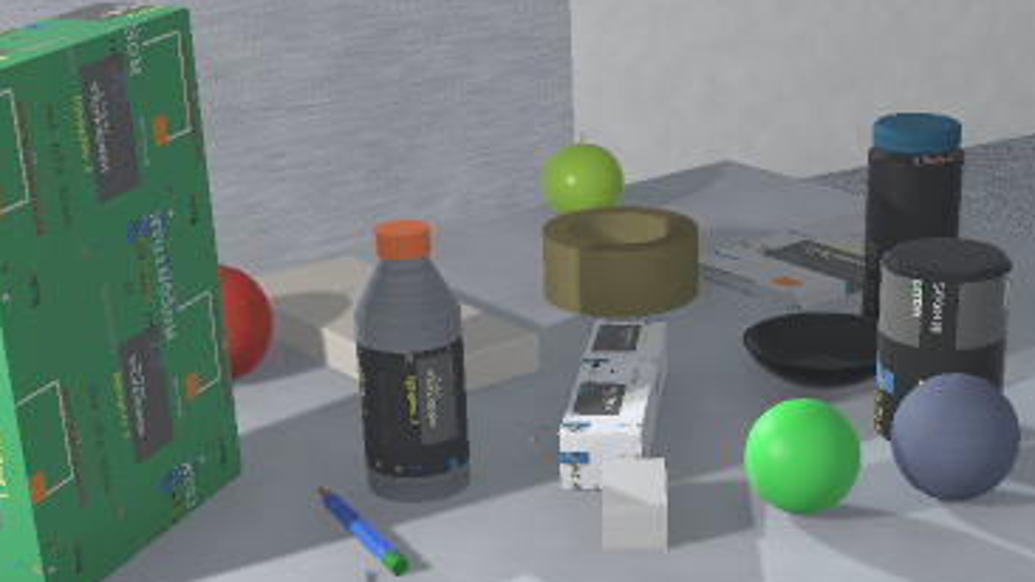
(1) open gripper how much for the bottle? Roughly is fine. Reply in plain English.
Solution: Width-wise, the bottle comes in at 2 in.
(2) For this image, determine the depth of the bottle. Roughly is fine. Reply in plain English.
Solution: The z-distance from the camera to the bottle is 39 in.
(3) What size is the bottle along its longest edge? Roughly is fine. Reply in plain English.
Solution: The overall length of the bottle works out to 6 in.
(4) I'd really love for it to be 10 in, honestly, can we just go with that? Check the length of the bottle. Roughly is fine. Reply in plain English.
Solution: The span of the bottle along its longest direction is 6 in.
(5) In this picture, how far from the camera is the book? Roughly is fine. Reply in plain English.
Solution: The book sits 53 in from the camera.
